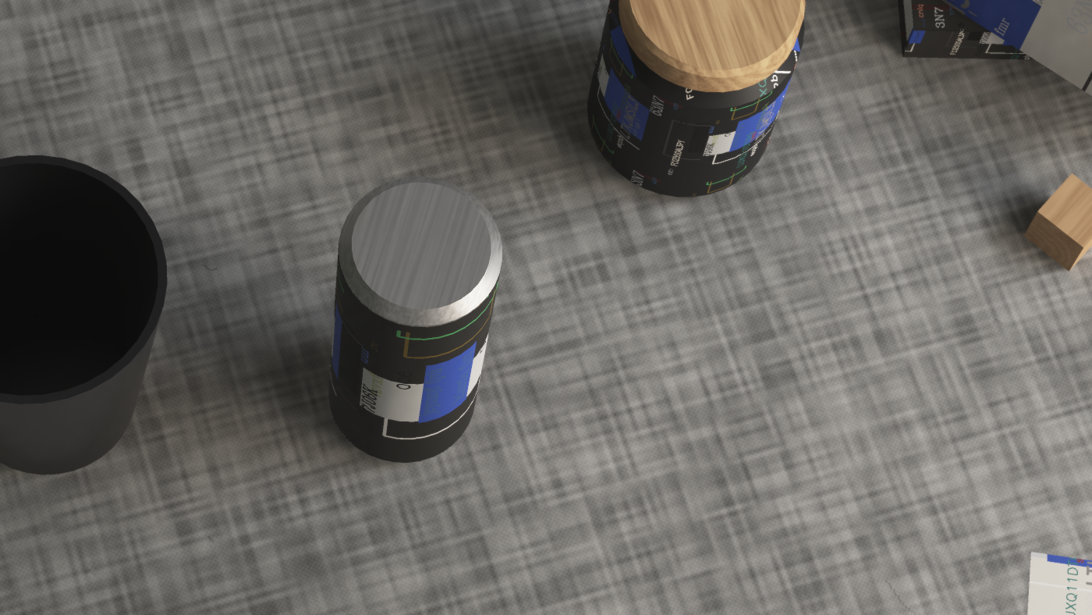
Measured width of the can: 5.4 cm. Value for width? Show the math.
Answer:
Physical span = 5.4 cm (given)
So the width is 5.4 cm.
